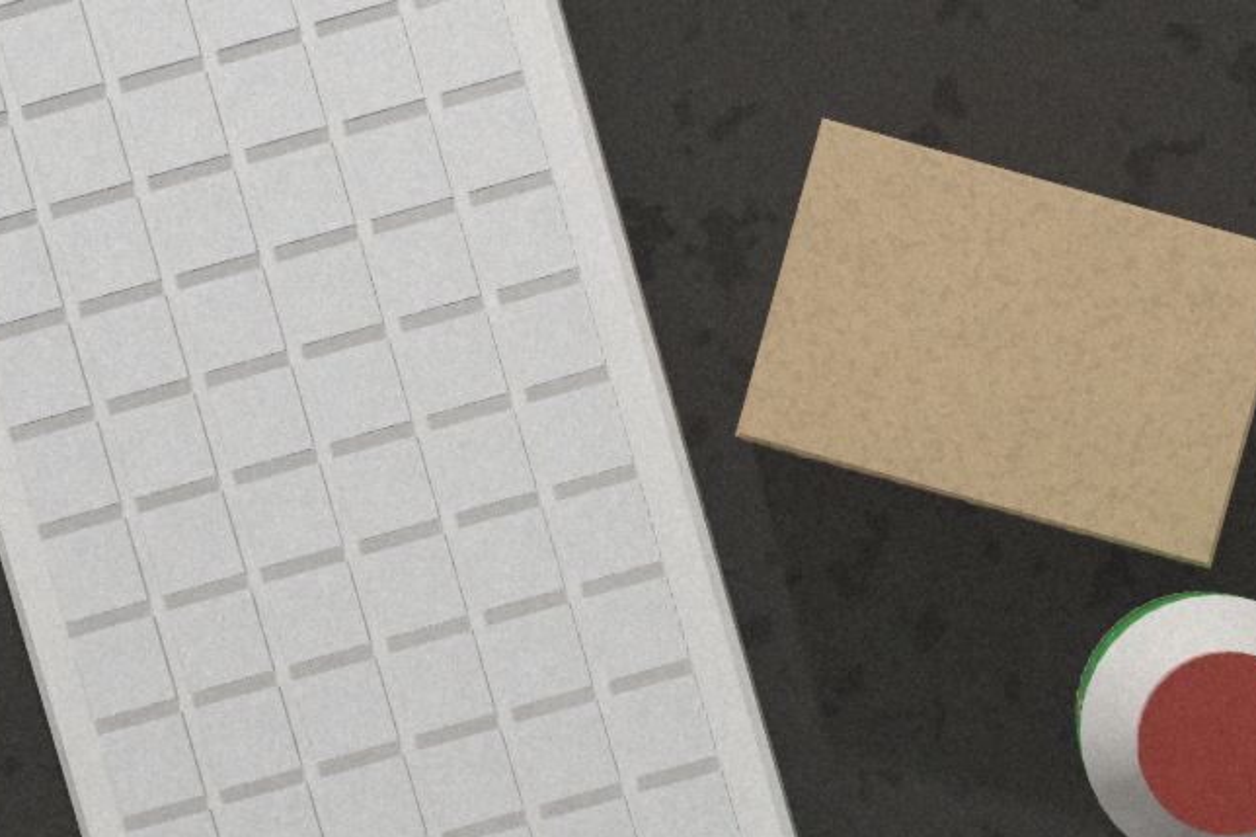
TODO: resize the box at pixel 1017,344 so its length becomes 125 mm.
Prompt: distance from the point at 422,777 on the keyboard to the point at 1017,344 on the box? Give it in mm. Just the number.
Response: 142

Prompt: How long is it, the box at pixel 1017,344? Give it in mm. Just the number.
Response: 89

